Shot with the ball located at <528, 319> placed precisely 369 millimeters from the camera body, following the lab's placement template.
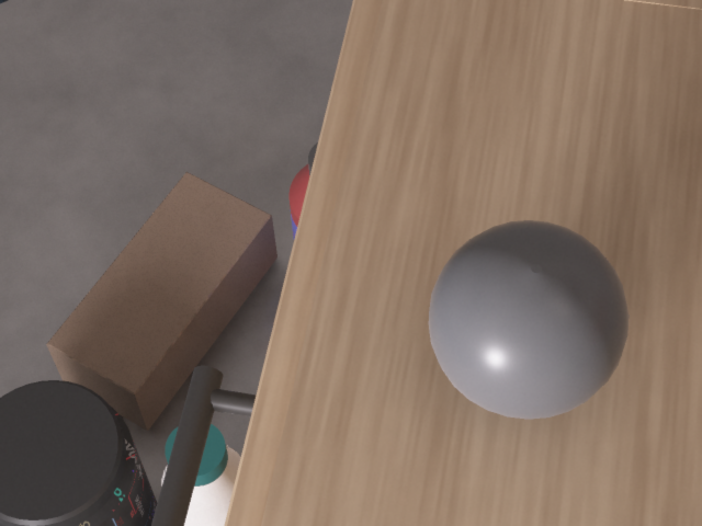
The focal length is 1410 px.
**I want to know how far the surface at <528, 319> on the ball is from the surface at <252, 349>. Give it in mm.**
approximately 510 millimeters

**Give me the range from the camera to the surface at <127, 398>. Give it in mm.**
approximately 808 millimeters

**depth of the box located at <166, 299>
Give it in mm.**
approximately 827 millimeters

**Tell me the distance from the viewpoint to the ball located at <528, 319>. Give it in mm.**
369 millimeters

